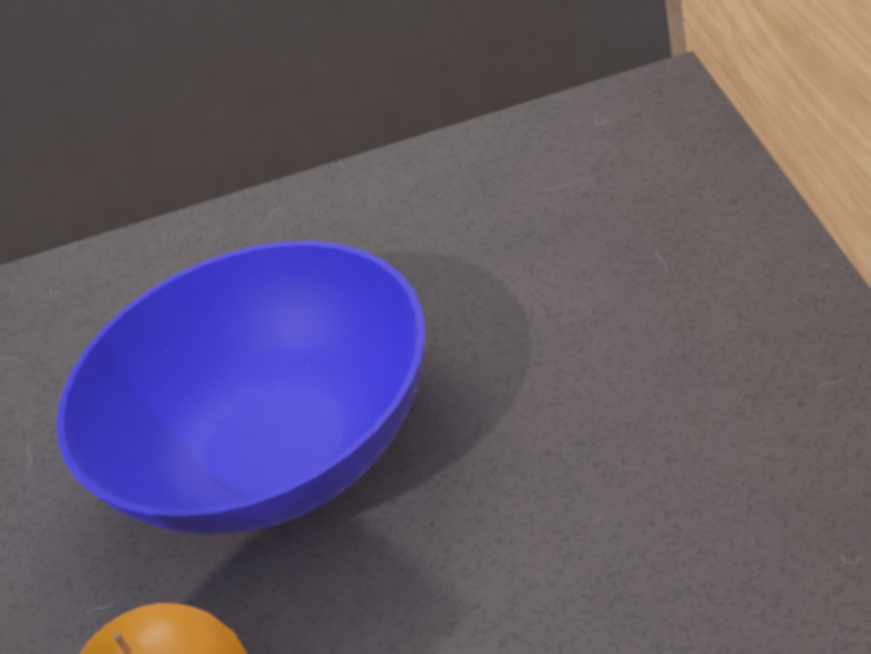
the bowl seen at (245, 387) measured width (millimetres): 161
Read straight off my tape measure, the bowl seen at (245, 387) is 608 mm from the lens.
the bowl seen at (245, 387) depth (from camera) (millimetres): 608
